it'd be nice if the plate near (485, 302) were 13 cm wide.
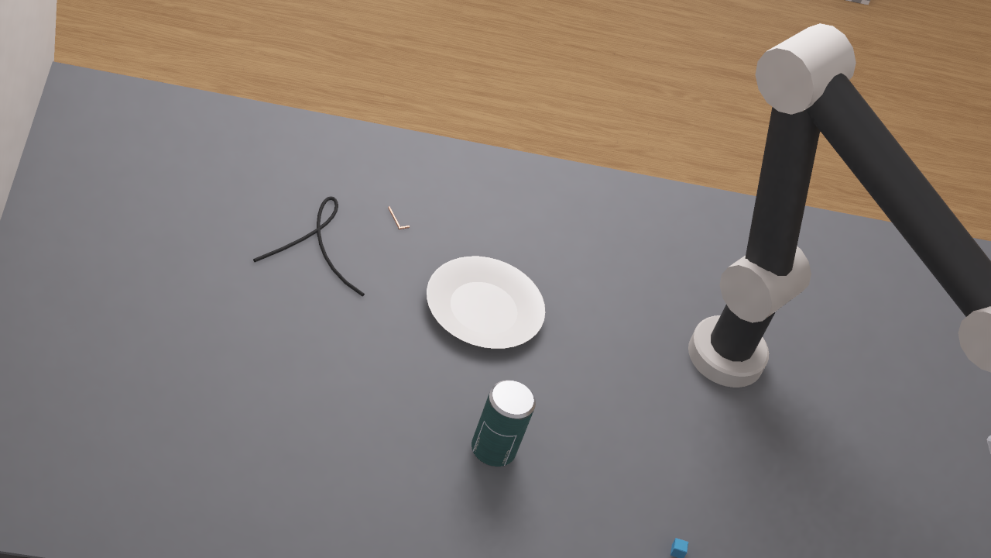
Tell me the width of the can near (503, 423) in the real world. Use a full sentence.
The can near (503, 423) measures 6 cm across.

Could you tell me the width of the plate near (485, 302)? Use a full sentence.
The width of the plate near (485, 302) is 18 cm.

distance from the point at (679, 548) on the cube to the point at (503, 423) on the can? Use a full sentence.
The direct distance between the point at (679, 548) on the cube and the point at (503, 423) on the can works out to 30 cm.

